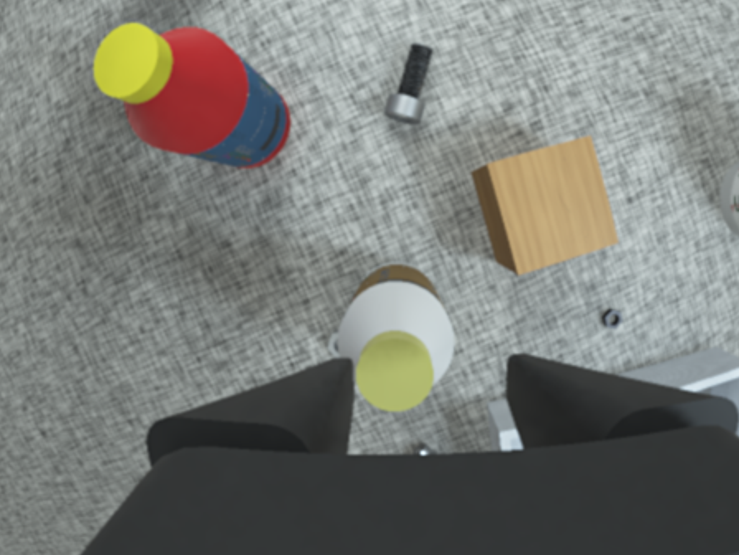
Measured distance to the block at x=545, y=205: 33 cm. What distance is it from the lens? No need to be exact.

33 cm

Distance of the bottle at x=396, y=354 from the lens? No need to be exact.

about 24 cm

